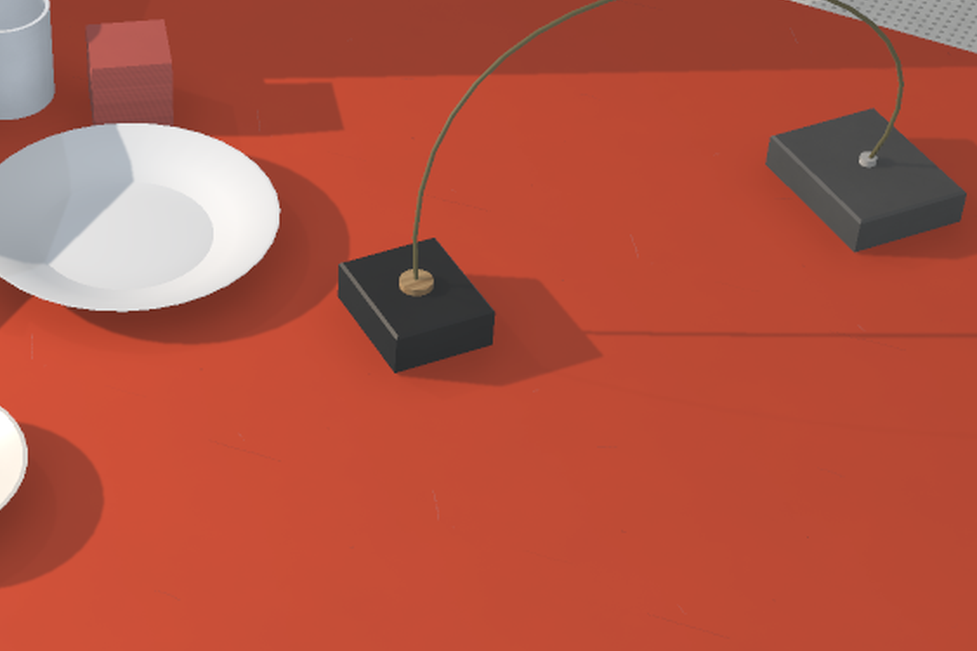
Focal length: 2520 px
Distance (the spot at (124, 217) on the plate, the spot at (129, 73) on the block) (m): 0.12
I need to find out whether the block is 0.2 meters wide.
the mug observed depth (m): 1.9
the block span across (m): 0.06
